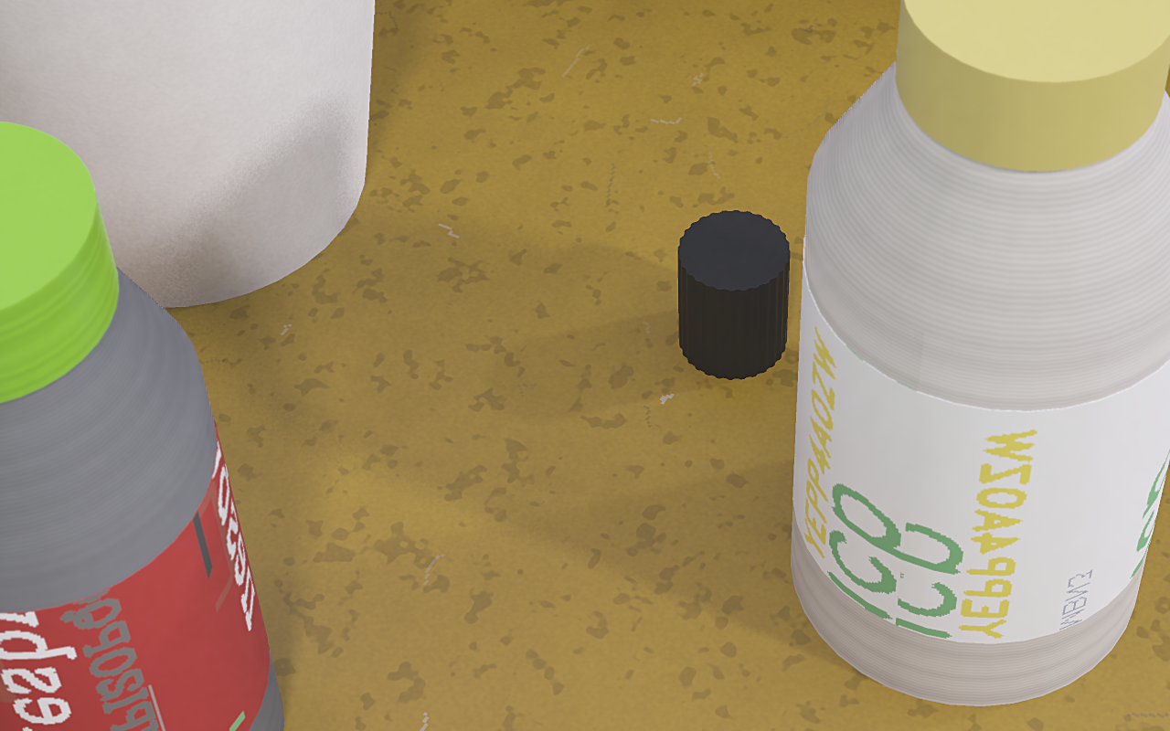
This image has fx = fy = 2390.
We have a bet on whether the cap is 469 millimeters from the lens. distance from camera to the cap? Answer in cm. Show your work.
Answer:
Actual span ~ 2.5 cm
Endpoints: (733, 210), (733, 378)
Apparent span = 378 - 210 = 168 px
Distance from the camera = focal length * actual span / apparent span = 2390 * 2.5 / 168 = 35.6 cm
